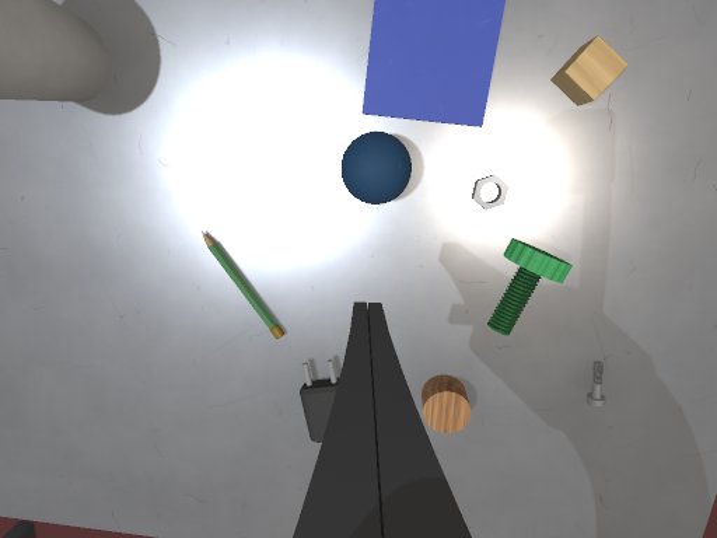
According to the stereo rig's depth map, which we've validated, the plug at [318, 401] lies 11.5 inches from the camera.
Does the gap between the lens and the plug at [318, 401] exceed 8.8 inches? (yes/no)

yes

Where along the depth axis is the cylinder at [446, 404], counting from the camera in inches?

10.9 inches from the camera.

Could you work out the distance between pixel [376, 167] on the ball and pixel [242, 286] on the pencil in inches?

I get 5.2 inches.

